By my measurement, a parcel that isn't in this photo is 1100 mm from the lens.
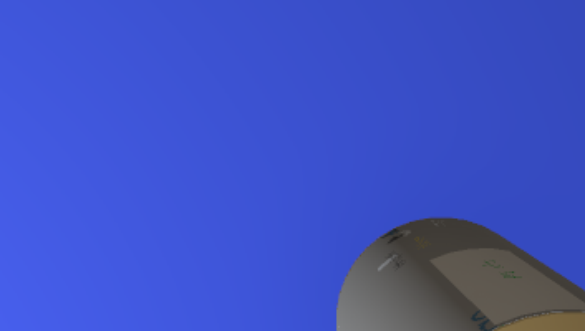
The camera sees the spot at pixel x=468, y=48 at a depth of 281 mm.
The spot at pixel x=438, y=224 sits 274 mm from the camera.
